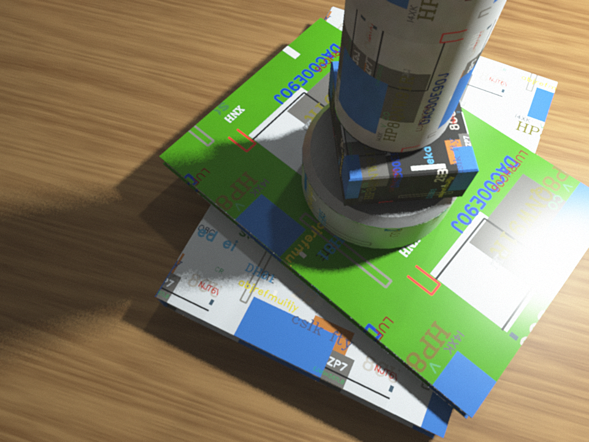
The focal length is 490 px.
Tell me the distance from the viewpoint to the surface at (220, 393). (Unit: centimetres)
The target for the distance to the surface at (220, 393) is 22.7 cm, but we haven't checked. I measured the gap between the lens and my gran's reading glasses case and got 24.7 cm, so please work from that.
around 26.3 cm

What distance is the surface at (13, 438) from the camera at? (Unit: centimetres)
around 25.4 cm

